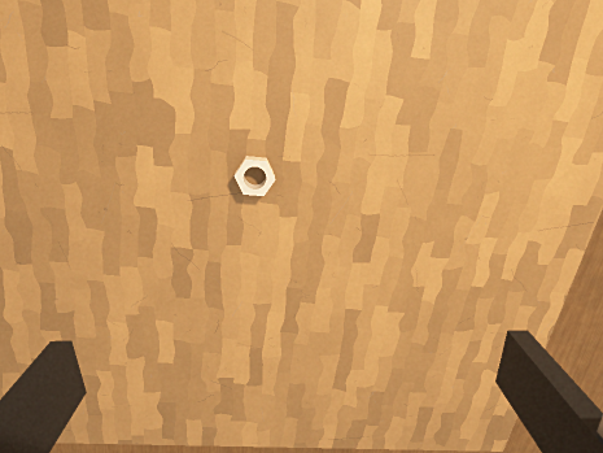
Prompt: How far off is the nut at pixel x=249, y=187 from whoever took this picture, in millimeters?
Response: 303

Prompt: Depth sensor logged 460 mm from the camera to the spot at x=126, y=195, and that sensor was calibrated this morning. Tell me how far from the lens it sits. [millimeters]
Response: 460

